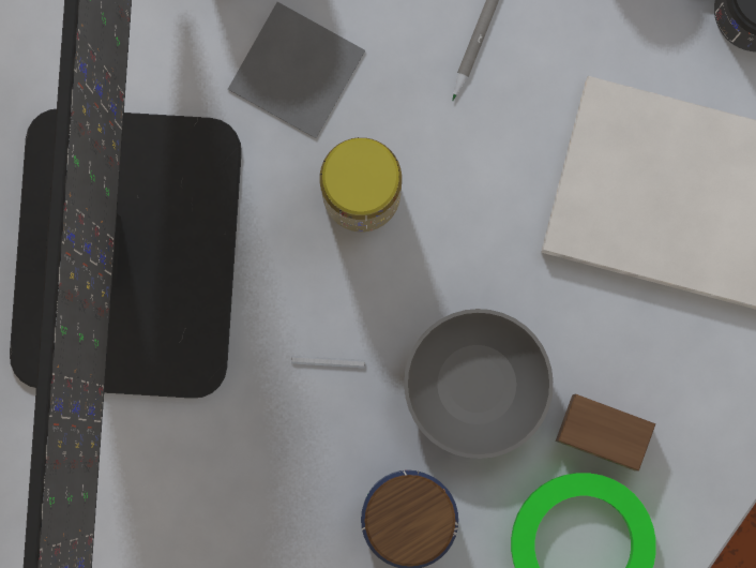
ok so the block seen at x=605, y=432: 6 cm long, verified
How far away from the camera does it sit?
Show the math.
Real size = 6.0 cm (from the question)
Opposite edges: (564, 417), (646, 447)
Apparent size = √((646 - 564)² + (447 - 417)²) = 87 px
Focal length ≈ 2930 px
Distance from the camera = focal length · real size / apparent size = 2930 · 6.0 / 87 = 202.1 cm
